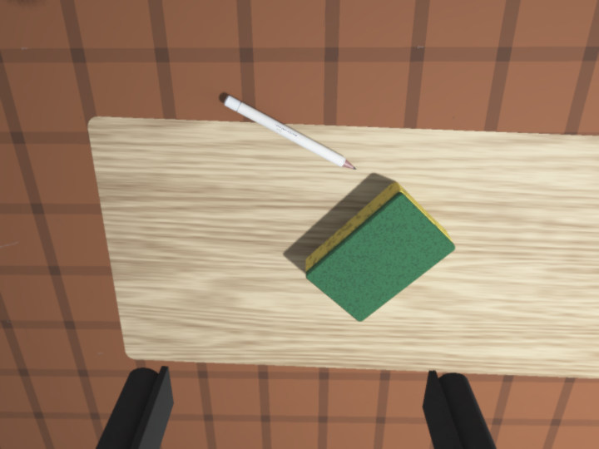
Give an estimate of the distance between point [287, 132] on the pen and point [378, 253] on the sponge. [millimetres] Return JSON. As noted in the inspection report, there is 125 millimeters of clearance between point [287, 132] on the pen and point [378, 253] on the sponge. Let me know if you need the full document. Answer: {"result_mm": 125}
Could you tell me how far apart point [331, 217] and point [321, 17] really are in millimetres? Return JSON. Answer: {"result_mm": 163}
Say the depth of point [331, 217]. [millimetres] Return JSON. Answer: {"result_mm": 416}
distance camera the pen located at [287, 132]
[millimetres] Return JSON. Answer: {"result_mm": 374}
